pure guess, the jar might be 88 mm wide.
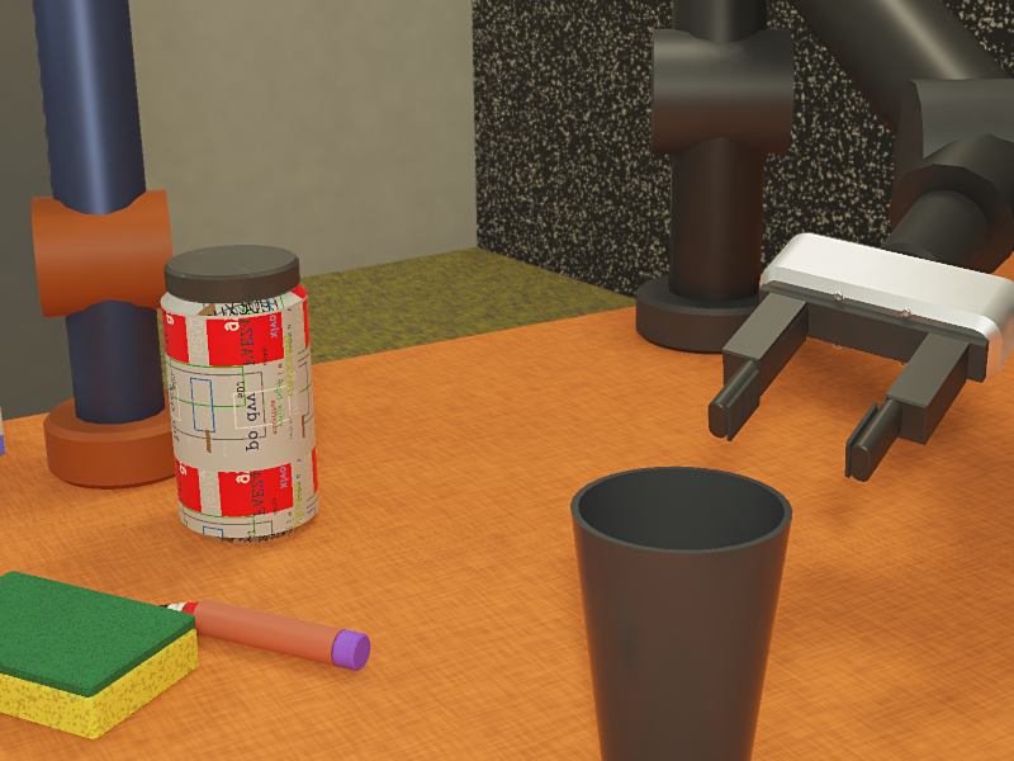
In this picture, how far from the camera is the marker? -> approx. 707 mm
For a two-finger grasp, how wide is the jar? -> approx. 75 mm
